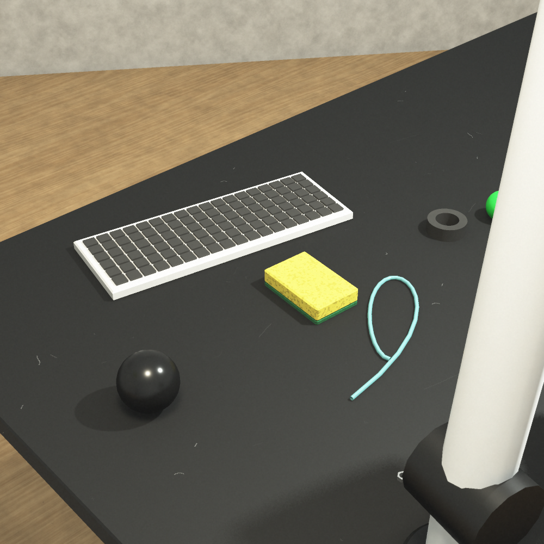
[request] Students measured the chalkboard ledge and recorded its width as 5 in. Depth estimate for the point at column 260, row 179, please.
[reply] 54 in
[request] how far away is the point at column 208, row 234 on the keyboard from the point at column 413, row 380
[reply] 14 in
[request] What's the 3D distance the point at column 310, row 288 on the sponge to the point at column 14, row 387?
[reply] 14 in
